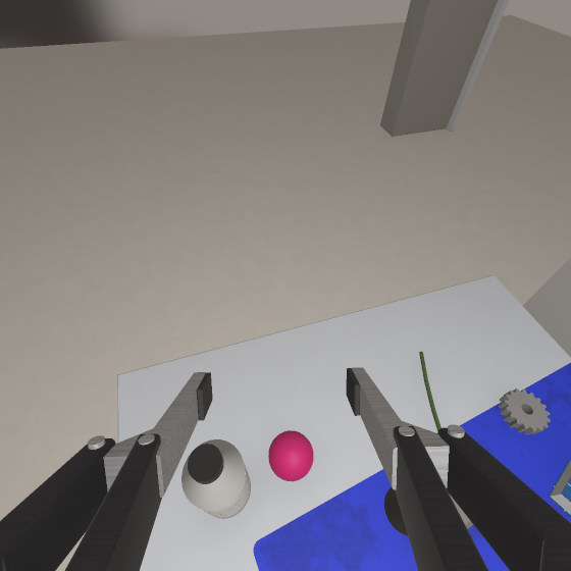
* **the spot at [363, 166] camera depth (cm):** 206
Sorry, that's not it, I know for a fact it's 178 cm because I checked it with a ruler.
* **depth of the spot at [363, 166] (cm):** 178
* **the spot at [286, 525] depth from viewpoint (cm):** 34
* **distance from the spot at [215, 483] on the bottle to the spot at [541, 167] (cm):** 229
